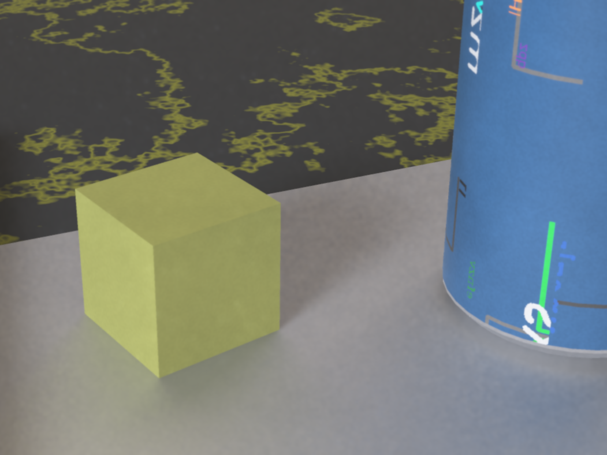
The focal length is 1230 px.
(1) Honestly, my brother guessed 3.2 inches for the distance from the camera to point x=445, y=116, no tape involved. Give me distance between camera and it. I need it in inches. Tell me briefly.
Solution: 17 inches, roughly.
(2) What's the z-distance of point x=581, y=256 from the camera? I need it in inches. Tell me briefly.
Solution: Looks like 11.1 inches.
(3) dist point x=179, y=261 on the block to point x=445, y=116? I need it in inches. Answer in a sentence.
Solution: They're about 7 inches apart.
